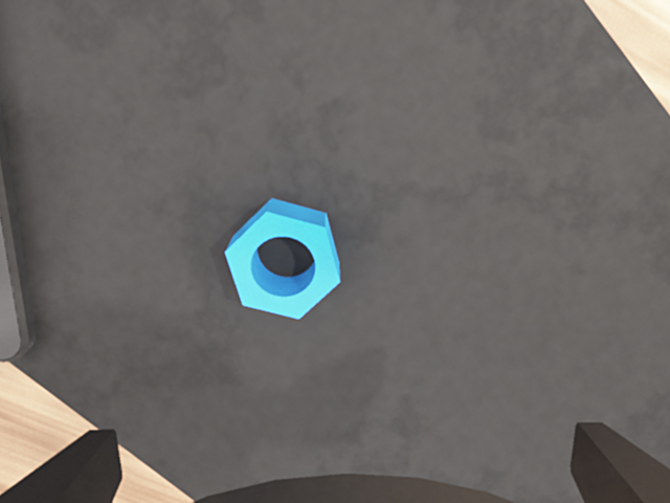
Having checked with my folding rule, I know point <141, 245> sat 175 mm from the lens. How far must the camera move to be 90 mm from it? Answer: 85 mm
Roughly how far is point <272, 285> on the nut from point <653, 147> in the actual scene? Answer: About 117 mm
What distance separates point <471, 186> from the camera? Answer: About 169 mm
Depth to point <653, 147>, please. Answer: About 166 mm
